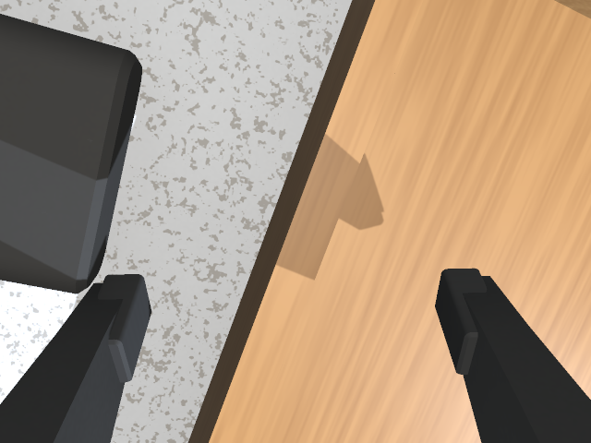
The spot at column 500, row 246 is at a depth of 10.4 cm.
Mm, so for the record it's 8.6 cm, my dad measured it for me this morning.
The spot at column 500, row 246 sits 8.6 cm from the camera.
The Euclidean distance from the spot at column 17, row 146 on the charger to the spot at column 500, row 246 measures 7.1 cm.
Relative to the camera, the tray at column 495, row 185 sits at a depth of 8.4 cm.
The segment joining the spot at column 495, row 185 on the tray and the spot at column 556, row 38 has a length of 2.4 cm.
